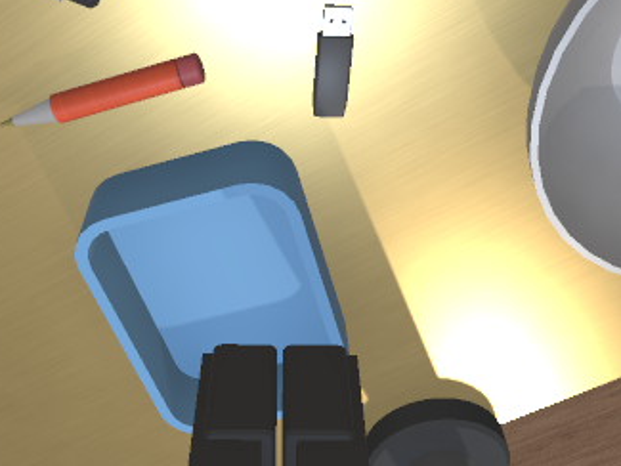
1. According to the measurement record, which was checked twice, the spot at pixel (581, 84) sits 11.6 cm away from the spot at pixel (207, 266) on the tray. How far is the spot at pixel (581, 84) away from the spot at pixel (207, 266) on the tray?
11.6 cm
